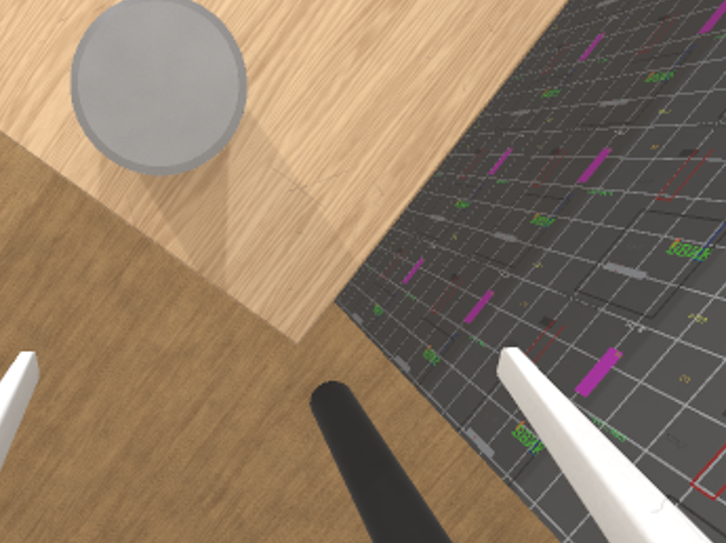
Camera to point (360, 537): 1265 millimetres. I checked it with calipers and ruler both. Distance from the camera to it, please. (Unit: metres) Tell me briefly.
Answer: 1.265 metres from the camera.
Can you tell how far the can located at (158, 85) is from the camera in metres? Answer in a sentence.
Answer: It's 0.218 metres away.
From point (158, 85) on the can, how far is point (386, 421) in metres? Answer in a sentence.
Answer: It comes to 1.079 metres.
